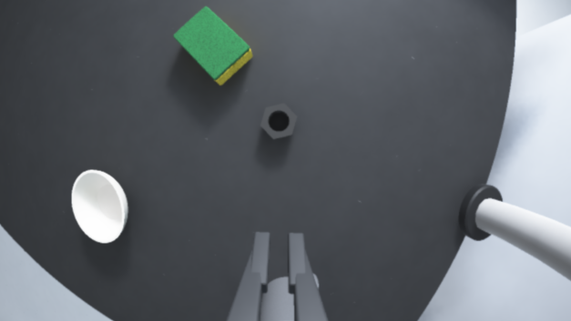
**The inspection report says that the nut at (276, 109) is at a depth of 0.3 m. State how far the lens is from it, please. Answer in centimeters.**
30 cm

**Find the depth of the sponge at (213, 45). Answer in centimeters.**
28.1 cm

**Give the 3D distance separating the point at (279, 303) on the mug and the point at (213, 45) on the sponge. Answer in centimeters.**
31.6 cm

